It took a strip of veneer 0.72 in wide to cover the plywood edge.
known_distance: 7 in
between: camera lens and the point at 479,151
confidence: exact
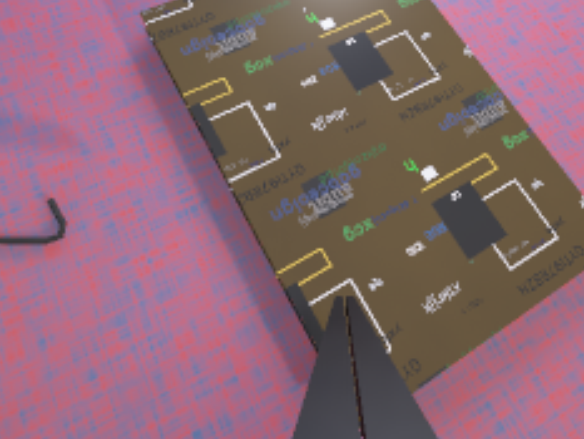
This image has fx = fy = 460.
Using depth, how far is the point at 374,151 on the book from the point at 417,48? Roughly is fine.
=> ~2 in
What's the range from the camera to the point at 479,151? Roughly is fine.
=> 7 in
